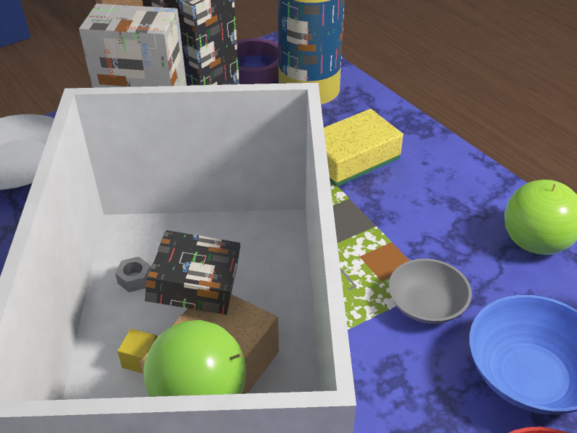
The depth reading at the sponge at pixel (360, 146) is 0.878 meters.
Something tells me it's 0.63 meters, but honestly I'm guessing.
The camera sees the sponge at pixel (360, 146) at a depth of 0.878 meters.
